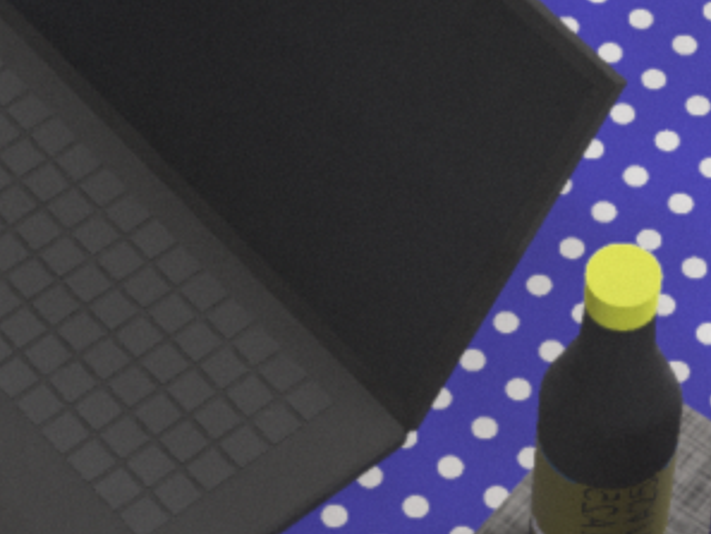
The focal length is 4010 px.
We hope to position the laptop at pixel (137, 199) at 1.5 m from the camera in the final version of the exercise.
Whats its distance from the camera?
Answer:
1.88 m.
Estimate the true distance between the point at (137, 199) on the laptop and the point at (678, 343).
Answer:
0.26 m.
